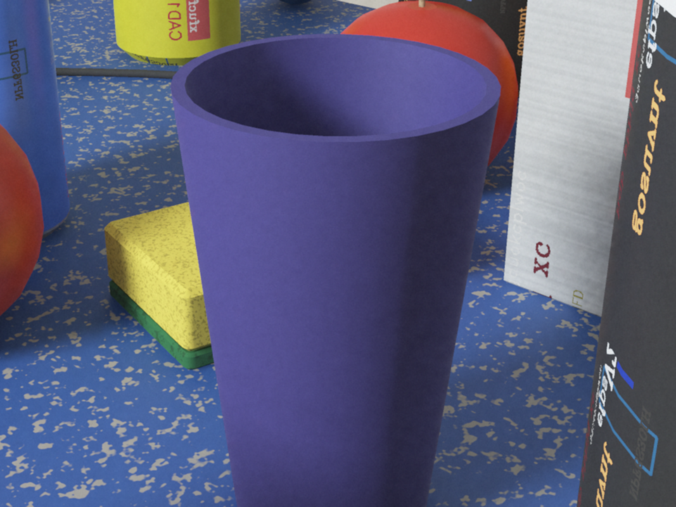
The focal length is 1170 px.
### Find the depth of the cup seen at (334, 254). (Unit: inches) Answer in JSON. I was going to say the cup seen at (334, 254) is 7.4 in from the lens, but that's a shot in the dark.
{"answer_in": 9.2}

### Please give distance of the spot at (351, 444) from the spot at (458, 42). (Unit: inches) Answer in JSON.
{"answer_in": 8.4}

